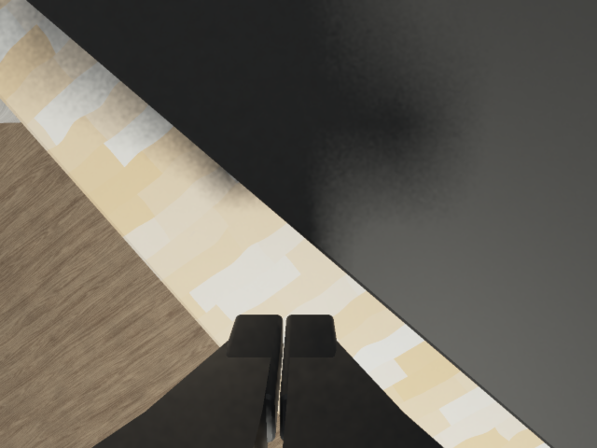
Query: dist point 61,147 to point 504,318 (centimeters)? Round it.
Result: 13 centimeters
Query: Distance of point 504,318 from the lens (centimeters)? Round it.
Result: 9 centimeters
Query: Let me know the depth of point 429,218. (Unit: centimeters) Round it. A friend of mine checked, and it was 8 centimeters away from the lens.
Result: 8 centimeters
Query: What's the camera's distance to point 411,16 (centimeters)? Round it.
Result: 7 centimeters
